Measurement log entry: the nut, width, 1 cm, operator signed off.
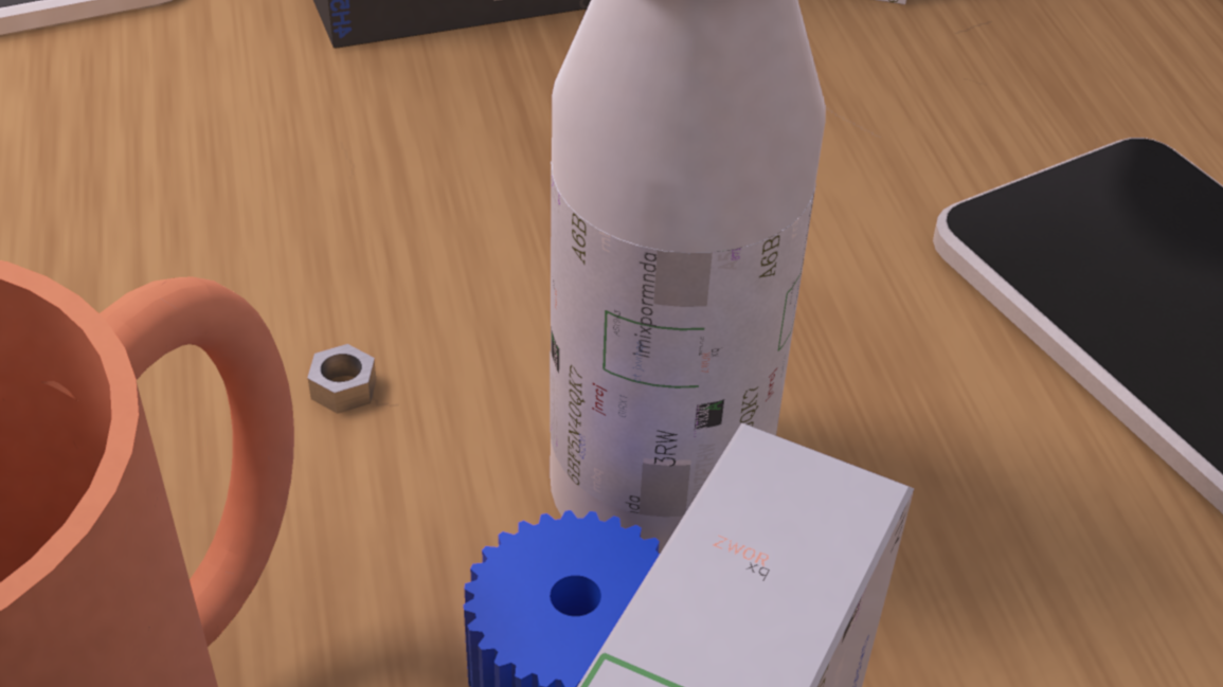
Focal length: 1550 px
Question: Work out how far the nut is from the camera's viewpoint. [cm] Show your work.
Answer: Physical size = 1.0 cm (as stated)
Edge pixels: (308, 384), (375, 373)
Size in the image = √((375 - 308)² + (384 - 373)²) = 68 px
Depth = focal length × physical size / size in the image = 1550 × 1.0 / 68 = 22.8 cm
